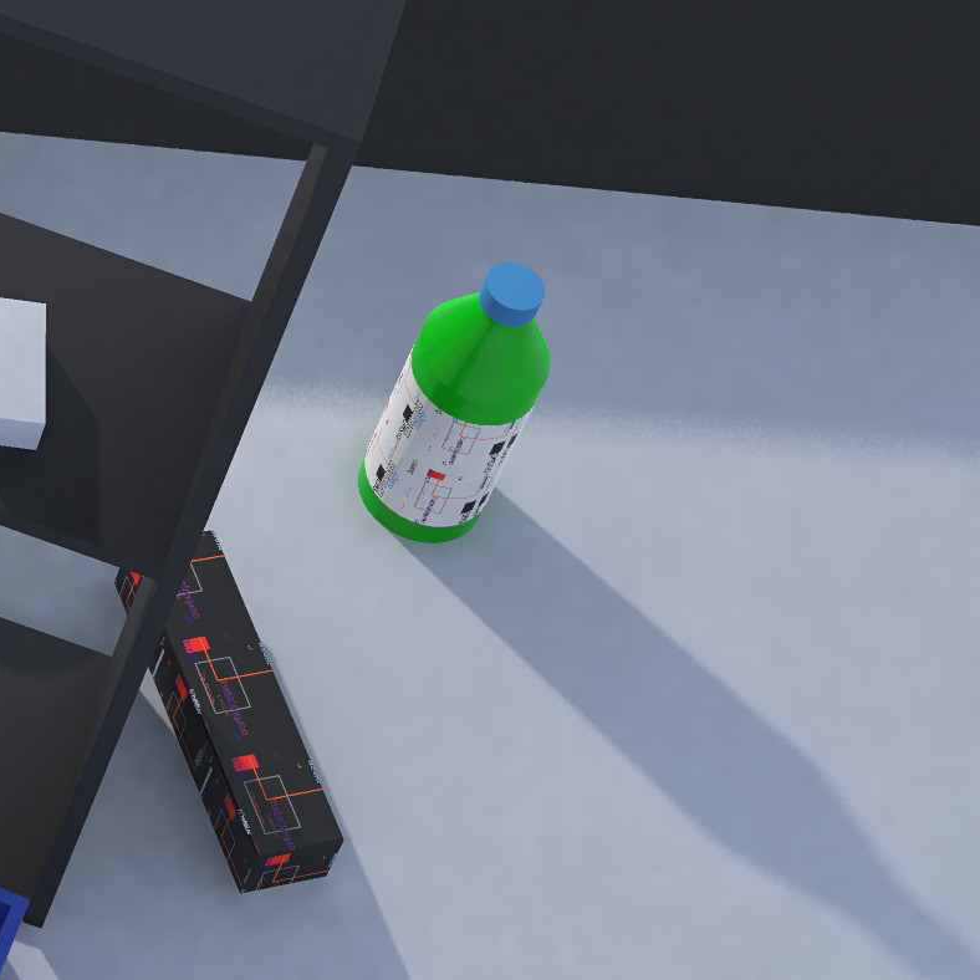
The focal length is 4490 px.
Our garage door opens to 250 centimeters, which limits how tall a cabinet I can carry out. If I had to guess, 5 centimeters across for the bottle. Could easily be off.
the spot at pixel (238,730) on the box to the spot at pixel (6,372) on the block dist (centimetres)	33
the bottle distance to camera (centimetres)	223
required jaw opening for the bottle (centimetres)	7
